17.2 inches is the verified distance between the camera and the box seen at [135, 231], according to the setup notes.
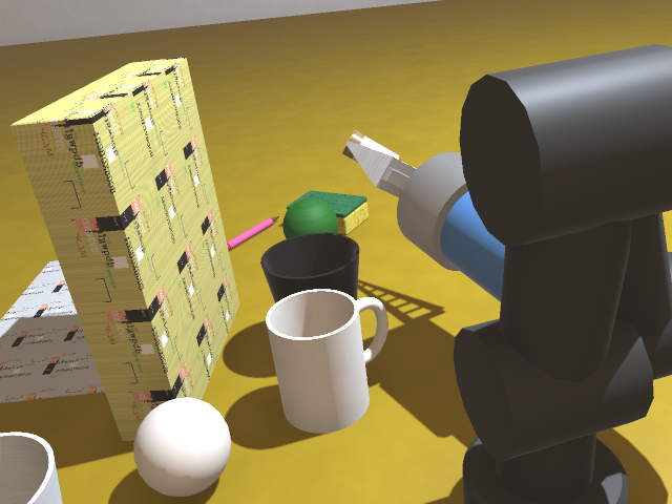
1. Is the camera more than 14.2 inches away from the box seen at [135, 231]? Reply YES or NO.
YES
